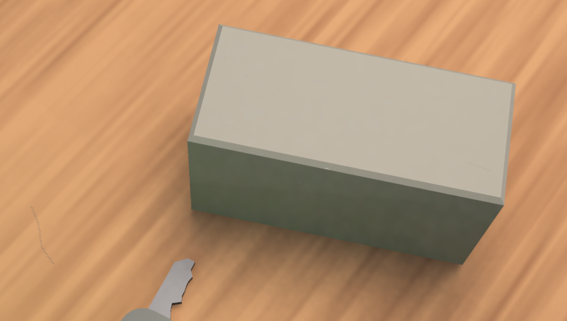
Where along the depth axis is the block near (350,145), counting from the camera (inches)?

10.6

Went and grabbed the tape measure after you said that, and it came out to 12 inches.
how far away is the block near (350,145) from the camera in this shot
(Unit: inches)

12

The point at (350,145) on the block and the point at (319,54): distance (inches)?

1.4

